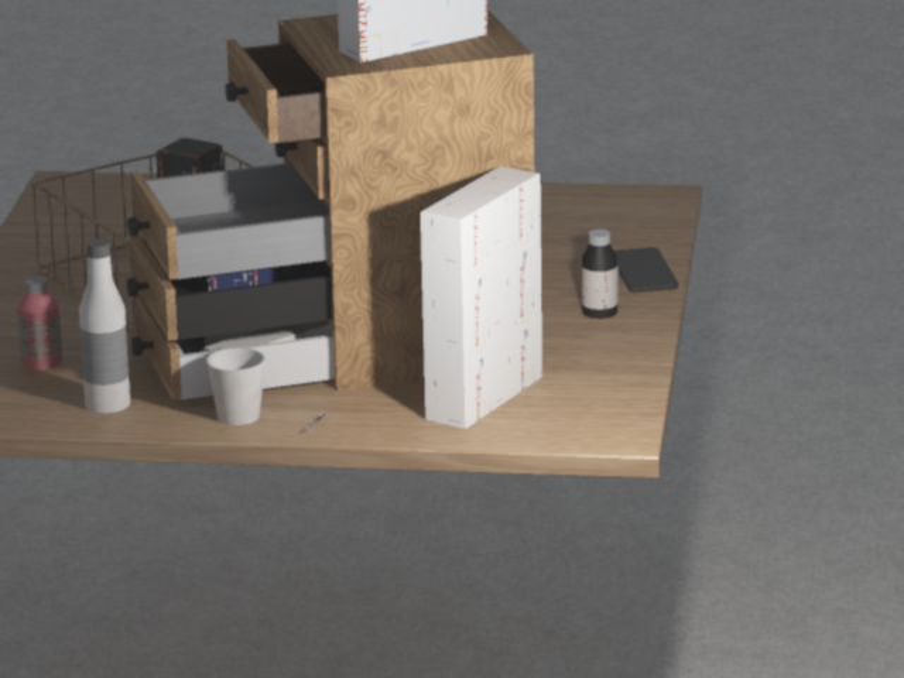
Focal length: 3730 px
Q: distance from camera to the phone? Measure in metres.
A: 5.37m
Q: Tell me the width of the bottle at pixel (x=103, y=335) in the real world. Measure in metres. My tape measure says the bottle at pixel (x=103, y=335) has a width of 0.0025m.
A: That 0.0025m doesn't fit this picture. I'd estimate 0.06m.
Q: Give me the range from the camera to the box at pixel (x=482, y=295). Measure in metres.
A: 4.86m
